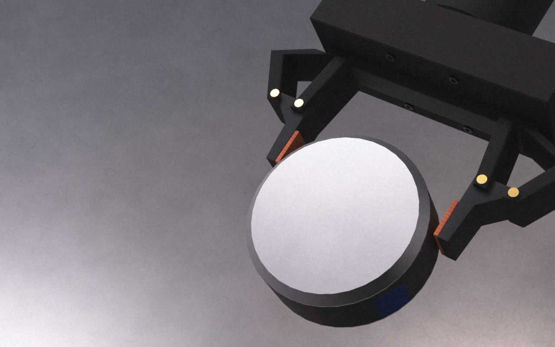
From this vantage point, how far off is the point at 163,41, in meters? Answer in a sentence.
The depth of the point at 163,41 is 1.024 m.

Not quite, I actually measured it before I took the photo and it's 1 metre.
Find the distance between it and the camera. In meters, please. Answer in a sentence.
In camera coordinates, the point at 163,41 has a depth of 1 m.

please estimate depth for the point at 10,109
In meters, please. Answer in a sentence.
The z-distance from the camera to the point at 10,109 is 0.908 m.

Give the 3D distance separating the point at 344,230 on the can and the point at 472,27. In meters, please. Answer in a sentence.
Measured in 3D, the distance from the point at 344,230 on the can to the point at 472,27 is 0.107 m.

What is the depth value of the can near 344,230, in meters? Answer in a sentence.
In camera coordinates, the can near 344,230 has a depth of 0.404 m.

